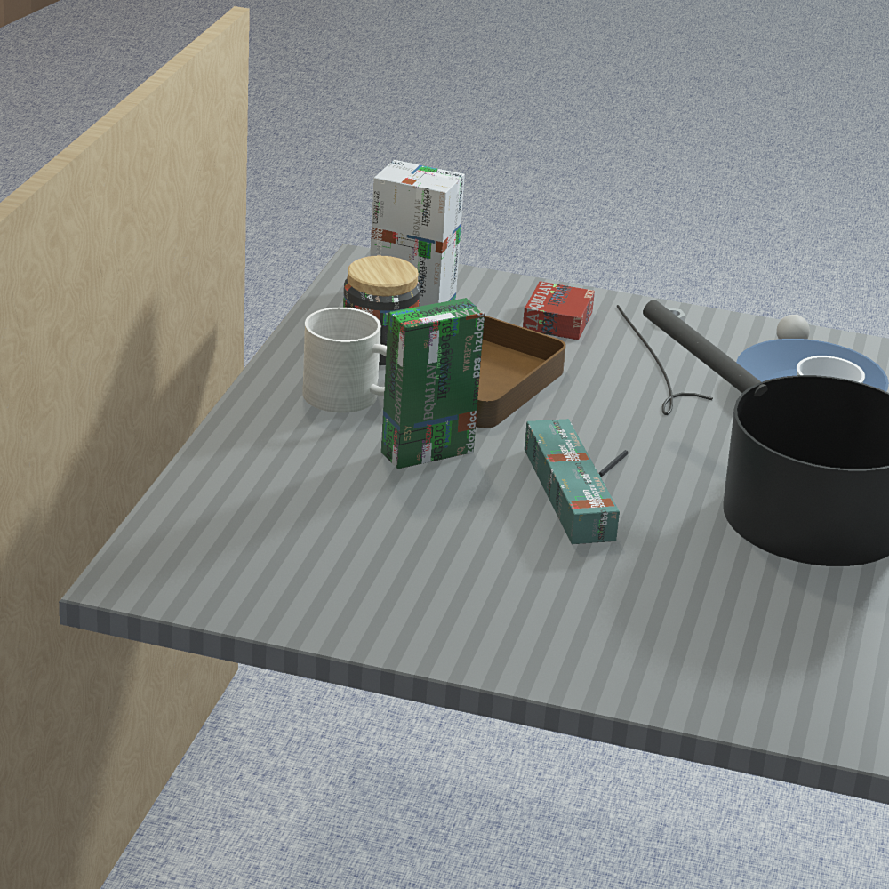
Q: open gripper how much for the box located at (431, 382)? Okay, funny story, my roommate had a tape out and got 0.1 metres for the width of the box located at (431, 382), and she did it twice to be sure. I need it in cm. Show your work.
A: Real size = 10.0 cm (your figure)
There's nothing to calculate: the width is 10.0 cm.
